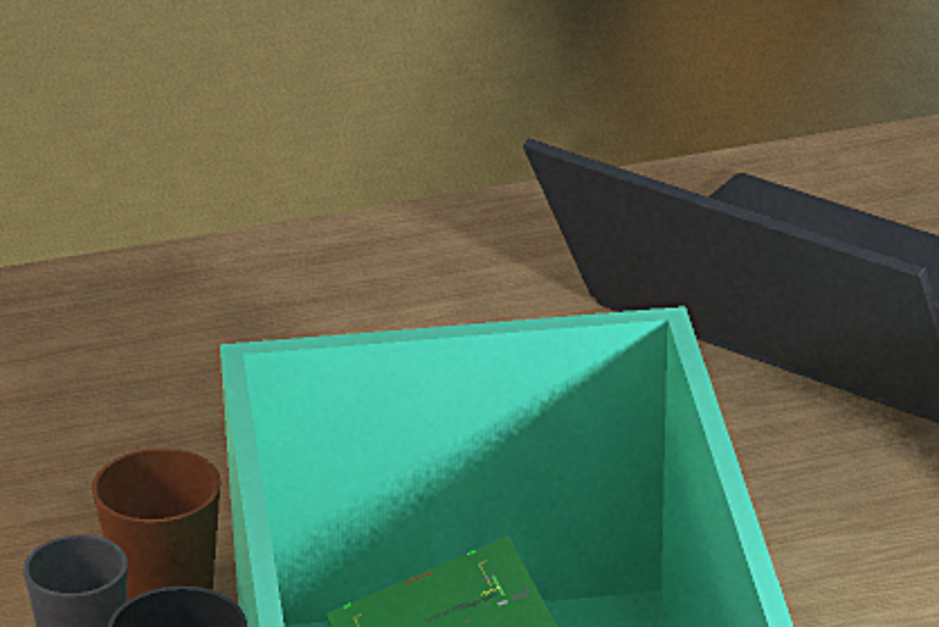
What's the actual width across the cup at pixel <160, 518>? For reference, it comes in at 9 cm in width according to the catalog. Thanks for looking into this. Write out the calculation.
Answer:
True size ≈ 9.0 cm, as given
So the width is 9.0 cm.
